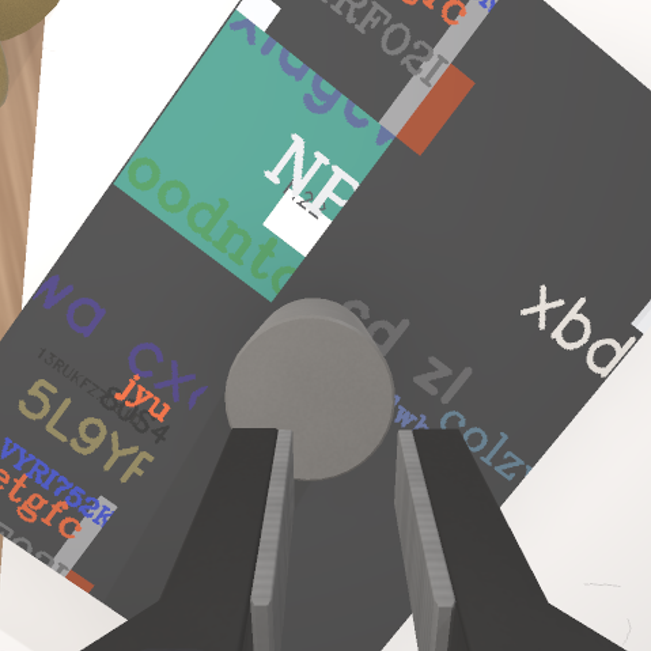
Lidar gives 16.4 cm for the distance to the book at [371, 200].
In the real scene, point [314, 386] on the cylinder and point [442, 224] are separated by 7.4 cm, point to point.
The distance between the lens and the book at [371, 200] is 16.4 cm.
